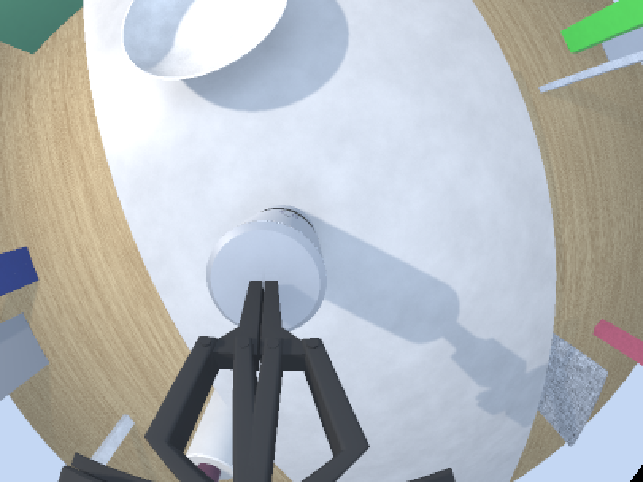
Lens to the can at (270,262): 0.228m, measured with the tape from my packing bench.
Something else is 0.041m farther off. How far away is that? 0.269m
